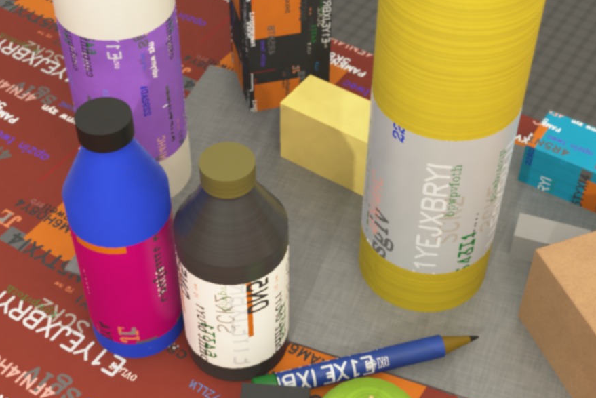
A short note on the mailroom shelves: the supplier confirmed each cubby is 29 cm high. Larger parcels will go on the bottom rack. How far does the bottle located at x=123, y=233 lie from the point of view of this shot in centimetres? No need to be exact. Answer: Somewhere near 56 cm.
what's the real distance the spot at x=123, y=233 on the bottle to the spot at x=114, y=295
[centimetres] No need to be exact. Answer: Close to 6 cm.
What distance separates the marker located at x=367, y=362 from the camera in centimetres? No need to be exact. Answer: Estimated at 63 cm.
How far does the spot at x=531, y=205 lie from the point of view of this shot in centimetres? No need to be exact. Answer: Roughly 74 cm.
